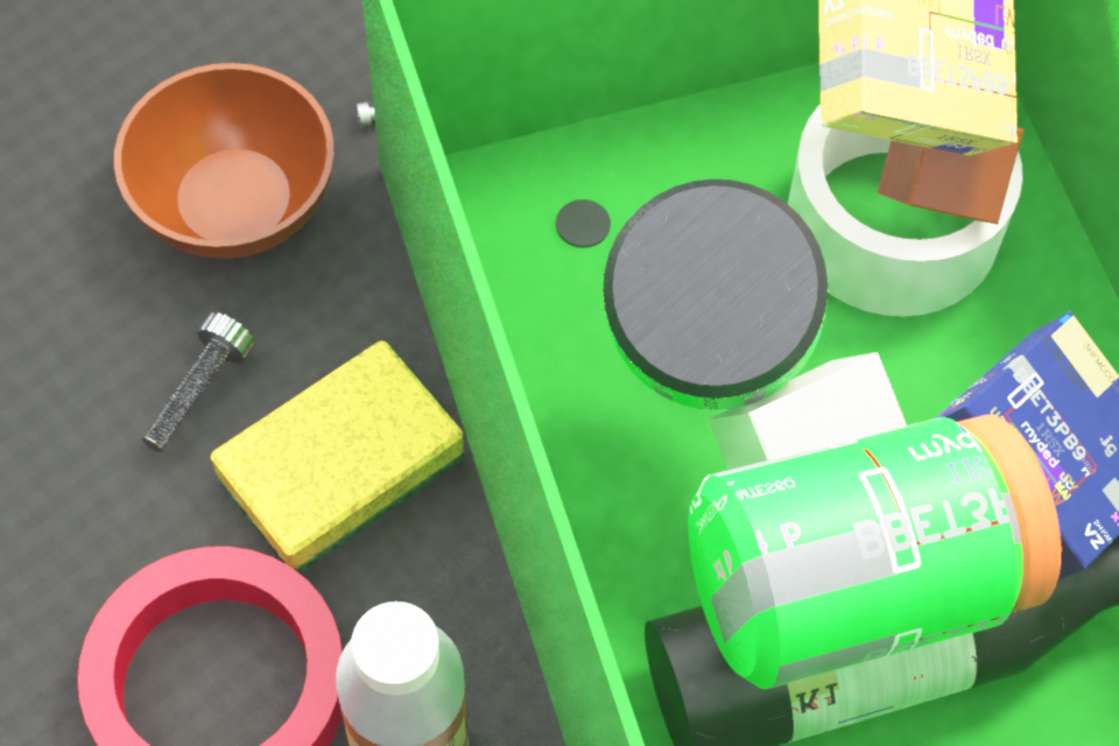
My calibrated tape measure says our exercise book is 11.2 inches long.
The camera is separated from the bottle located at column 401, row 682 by 29 inches.
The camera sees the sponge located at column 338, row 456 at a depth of 34.5 inches.
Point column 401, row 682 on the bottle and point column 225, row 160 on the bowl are 12.8 inches apart.
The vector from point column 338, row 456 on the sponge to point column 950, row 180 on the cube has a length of 10.9 inches.
